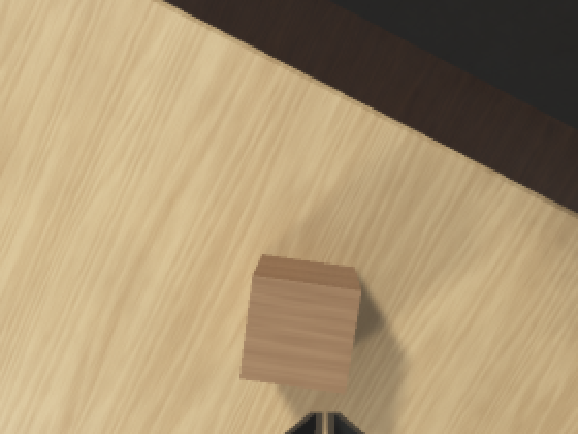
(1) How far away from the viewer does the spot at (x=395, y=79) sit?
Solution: around 38.8 inches
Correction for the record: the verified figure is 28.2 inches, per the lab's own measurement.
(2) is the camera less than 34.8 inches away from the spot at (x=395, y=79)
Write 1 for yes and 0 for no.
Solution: 1
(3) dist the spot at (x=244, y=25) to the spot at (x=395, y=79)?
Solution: around 7.1 inches
